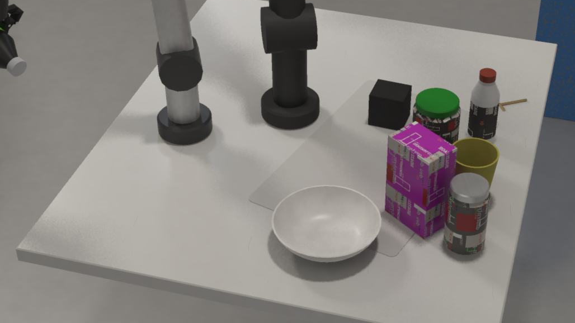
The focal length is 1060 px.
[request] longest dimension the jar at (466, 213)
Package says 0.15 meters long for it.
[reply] 0.15 meters.
